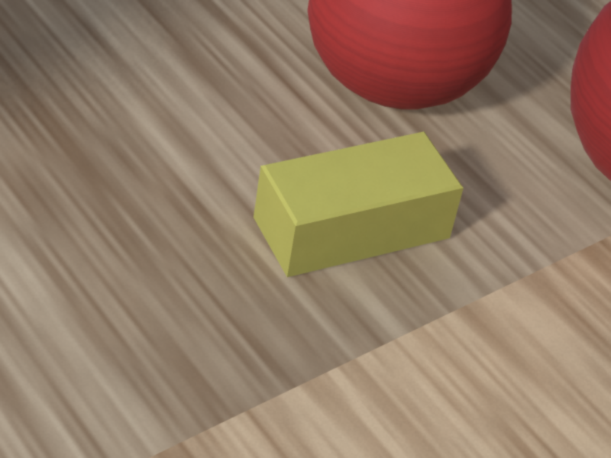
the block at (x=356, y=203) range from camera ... 441 mm.
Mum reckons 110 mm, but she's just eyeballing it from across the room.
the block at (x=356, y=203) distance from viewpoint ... 441 mm.
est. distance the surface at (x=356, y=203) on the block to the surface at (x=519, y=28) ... 141 mm.
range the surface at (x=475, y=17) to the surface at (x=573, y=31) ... 92 mm.
